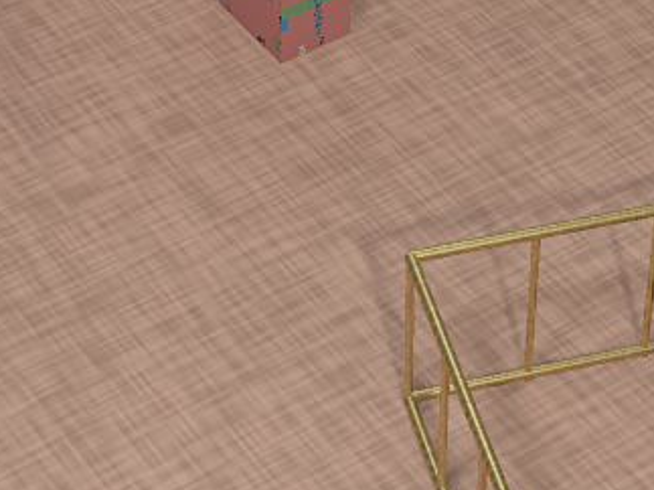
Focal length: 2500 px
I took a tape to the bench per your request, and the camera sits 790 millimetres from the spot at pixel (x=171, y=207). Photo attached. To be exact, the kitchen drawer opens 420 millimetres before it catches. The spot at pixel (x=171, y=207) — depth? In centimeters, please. 79
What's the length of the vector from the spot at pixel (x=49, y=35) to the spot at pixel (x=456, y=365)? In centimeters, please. 25.2
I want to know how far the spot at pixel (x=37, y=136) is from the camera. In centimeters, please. 81.4
